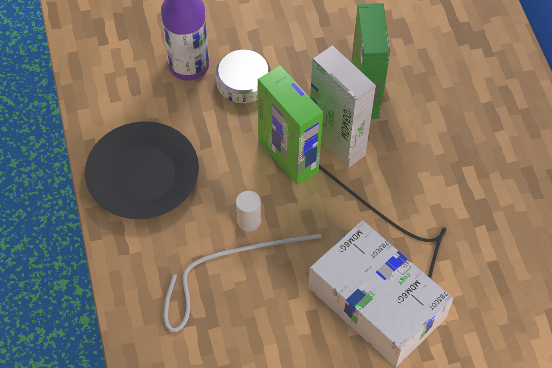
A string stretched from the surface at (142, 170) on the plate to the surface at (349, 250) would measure 0.35 m.
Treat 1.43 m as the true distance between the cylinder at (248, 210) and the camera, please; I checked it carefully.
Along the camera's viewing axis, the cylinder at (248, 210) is 1.43 m out.
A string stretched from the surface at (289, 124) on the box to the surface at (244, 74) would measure 0.19 m.
